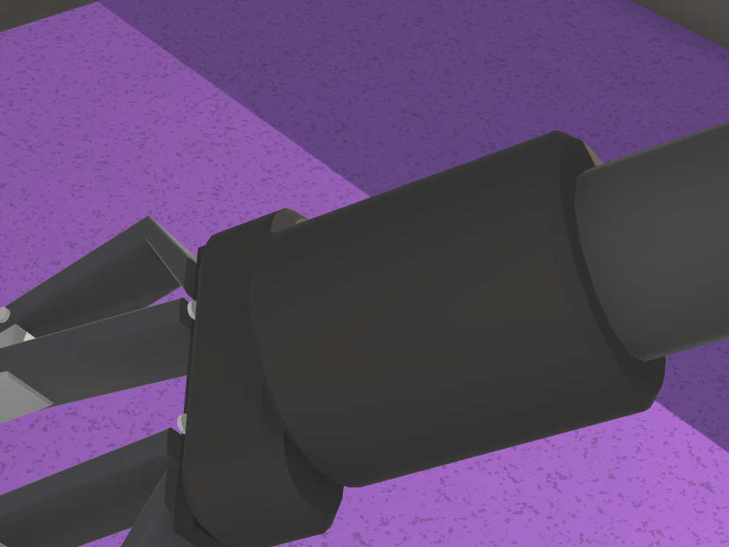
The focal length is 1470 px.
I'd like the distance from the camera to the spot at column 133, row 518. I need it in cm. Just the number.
38.5

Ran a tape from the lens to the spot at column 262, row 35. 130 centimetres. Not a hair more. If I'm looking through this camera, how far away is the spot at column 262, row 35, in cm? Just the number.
130

